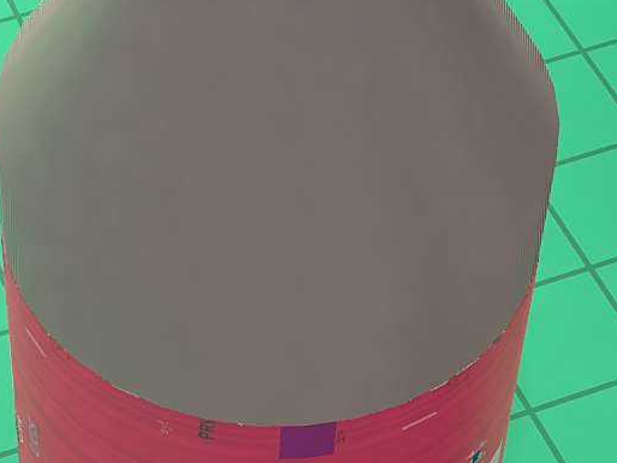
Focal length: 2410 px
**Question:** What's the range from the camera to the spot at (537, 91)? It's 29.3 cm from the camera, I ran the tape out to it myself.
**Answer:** 29.3 cm

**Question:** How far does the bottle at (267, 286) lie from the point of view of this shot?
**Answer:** 27.4 cm

